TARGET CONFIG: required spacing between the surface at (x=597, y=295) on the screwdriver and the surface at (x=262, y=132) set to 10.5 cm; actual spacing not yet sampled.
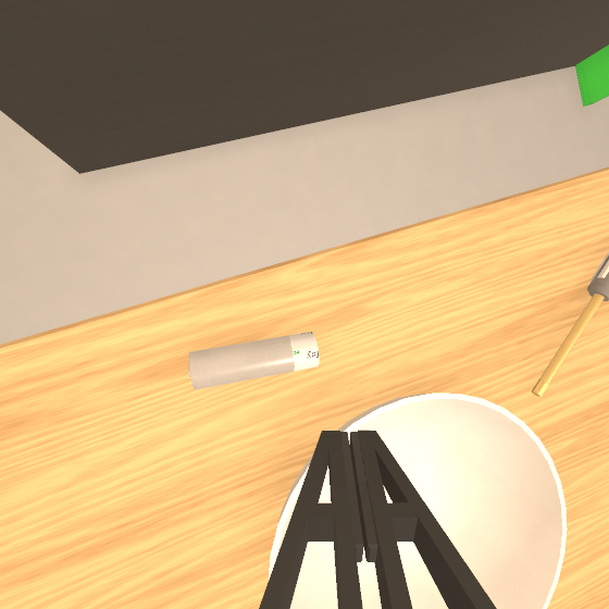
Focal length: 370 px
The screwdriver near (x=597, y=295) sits 26.2 cm from the camera.
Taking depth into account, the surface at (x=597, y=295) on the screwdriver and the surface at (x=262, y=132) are 87.8 cm apart.
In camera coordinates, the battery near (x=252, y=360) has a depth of 20.1 cm.
